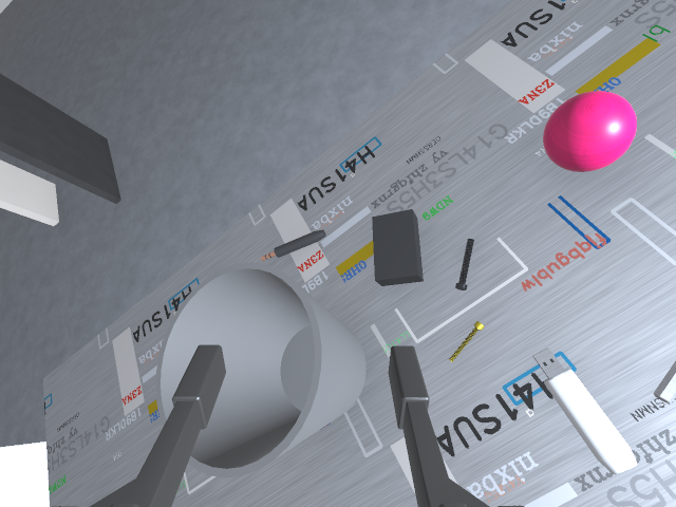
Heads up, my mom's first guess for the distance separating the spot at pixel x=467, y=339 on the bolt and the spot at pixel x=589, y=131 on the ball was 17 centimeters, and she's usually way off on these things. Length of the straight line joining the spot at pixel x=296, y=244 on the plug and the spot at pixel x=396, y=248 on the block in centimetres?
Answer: 8 centimeters
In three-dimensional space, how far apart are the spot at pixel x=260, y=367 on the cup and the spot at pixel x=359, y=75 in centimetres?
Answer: 112 centimeters
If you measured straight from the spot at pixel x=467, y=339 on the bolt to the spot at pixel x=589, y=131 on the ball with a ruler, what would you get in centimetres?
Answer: 12 centimeters
